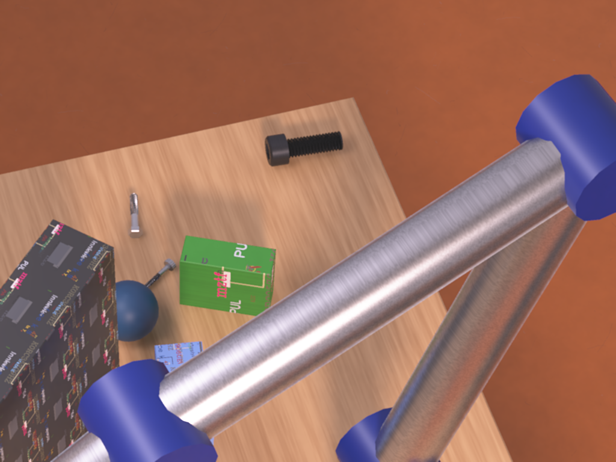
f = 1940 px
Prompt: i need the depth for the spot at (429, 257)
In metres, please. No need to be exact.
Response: 1.2

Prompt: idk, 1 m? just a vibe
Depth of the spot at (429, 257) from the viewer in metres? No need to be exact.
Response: 1.2

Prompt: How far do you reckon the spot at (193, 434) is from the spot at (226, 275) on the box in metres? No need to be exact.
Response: 0.6

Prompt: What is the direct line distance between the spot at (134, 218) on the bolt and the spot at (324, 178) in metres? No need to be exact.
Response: 0.2

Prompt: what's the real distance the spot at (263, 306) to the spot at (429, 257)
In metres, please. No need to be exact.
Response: 0.6

